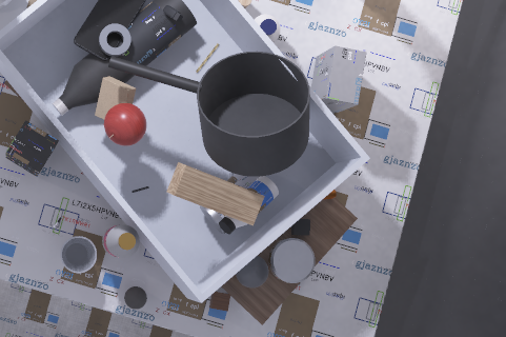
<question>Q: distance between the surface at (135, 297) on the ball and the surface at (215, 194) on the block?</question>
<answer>0.29 m</answer>
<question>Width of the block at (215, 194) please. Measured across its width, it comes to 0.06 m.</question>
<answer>0.06 m</answer>
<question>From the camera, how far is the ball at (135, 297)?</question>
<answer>3.14 m</answer>
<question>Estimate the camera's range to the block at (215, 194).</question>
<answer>2.99 m</answer>
